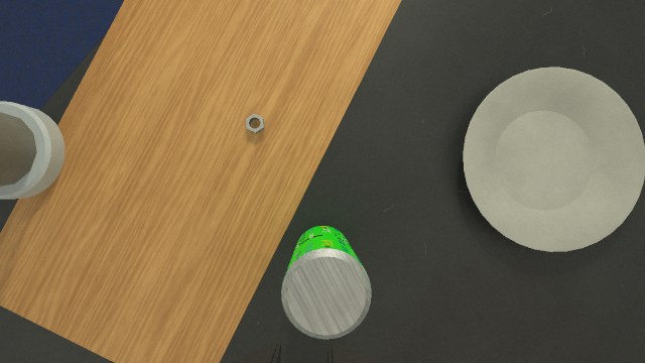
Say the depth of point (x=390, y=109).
33.2 cm

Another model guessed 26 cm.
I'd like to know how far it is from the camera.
33.2 cm

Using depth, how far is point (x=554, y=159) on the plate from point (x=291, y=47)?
28.1 cm

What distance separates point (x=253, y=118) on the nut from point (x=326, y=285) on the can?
19 cm

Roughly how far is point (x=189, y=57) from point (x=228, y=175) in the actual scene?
12.2 cm

